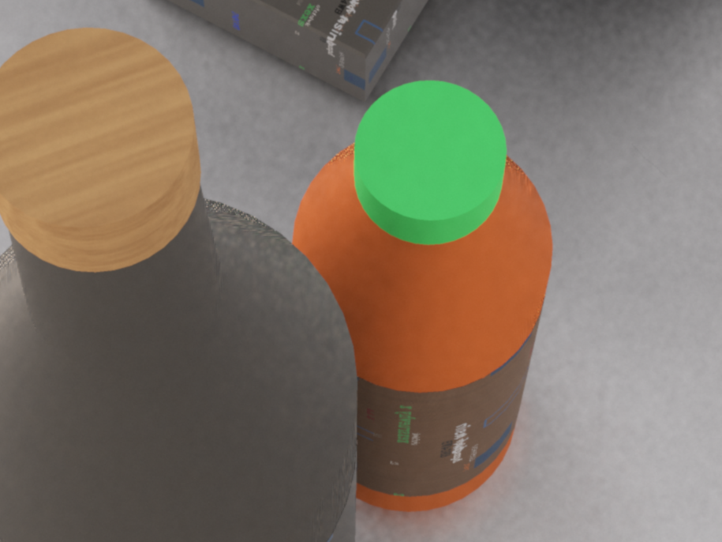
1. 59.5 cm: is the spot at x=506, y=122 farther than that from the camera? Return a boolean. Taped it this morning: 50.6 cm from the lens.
False
